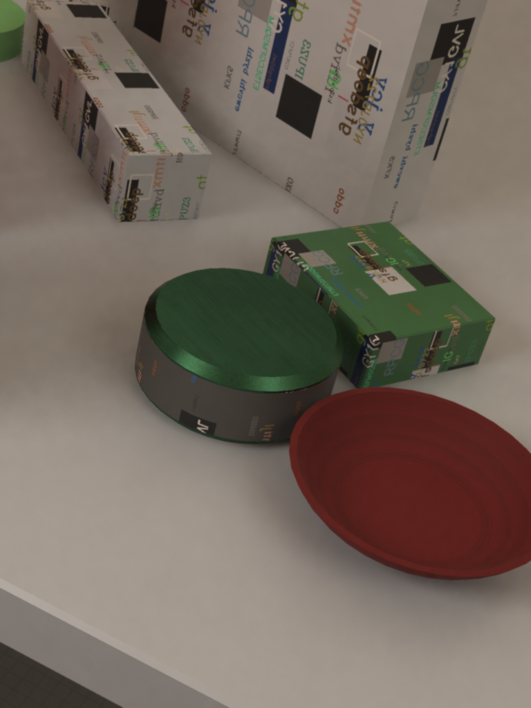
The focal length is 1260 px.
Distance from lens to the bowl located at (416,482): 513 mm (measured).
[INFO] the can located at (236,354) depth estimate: 504 mm
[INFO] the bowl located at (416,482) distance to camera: 513 mm
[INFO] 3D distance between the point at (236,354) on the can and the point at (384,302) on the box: 97 mm
